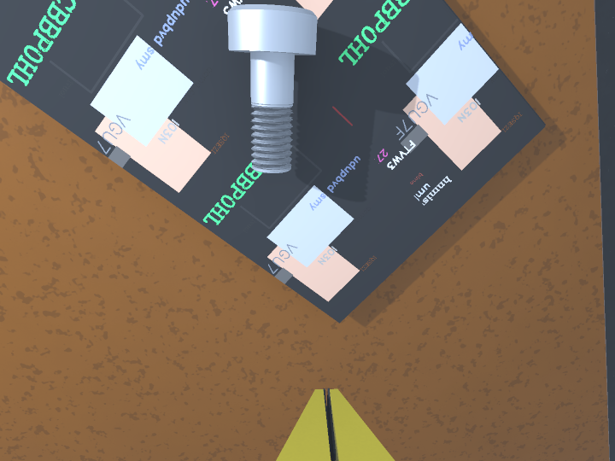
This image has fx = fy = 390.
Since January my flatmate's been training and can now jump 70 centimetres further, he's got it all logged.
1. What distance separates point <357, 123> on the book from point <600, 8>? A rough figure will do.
Approximately 121 centimetres.
